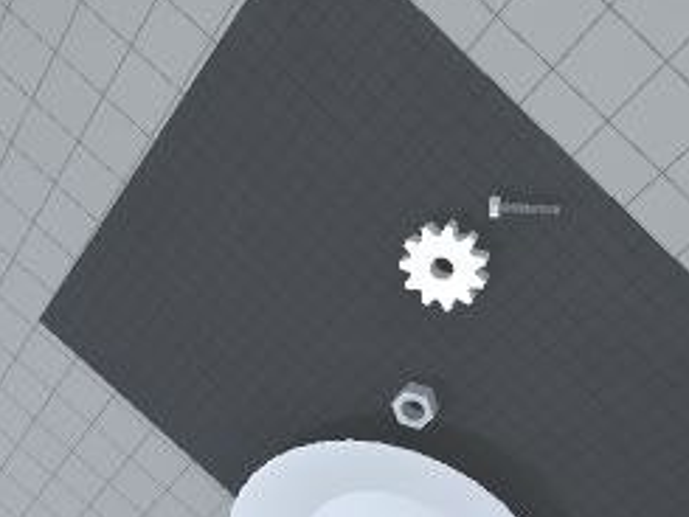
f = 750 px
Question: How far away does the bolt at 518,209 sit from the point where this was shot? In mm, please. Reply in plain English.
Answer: Estimated at 317 millimetres.

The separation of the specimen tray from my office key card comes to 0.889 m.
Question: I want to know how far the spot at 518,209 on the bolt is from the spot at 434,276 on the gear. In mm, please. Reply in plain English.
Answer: Close to 50 millimetres.

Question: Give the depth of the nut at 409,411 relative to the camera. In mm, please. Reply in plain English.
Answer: Its depth is about 376 millimetres.

